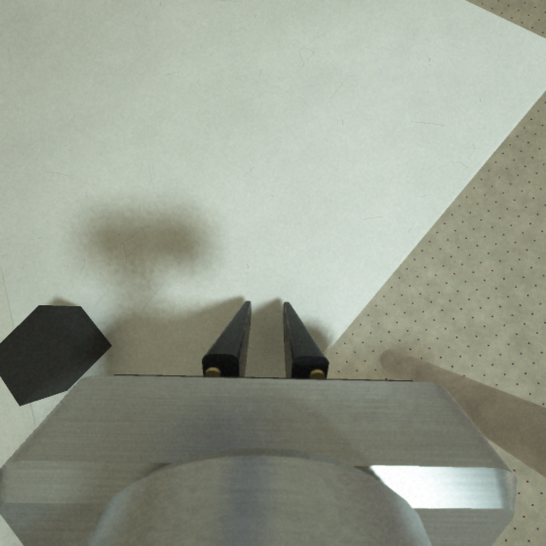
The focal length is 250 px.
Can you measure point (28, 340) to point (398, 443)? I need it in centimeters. 18.3cm
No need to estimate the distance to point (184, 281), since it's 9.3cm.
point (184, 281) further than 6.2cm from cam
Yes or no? yes
